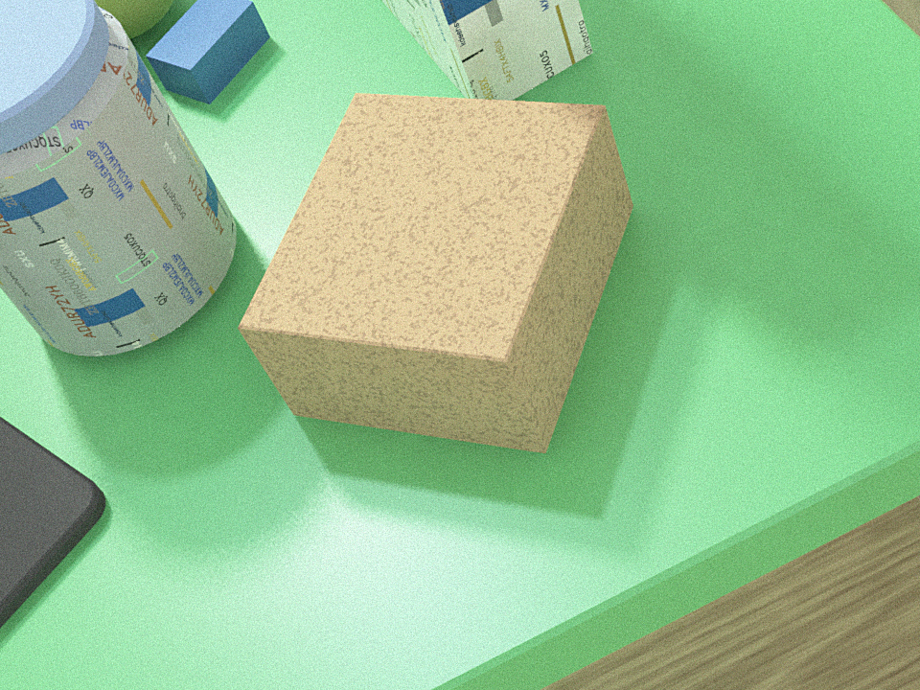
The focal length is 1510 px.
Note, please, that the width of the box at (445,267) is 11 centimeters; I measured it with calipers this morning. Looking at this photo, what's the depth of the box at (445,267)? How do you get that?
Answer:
Real span ≈ 11.0 cm (given)
Opposite edges: (299, 207), (595, 312)
Span in pixels = √((595 - 299)² + (312 - 207)²) = 314 px
Depth = focal length × real span / span in pixels = 1510 × 11.0 / 314 = 52.9 cm
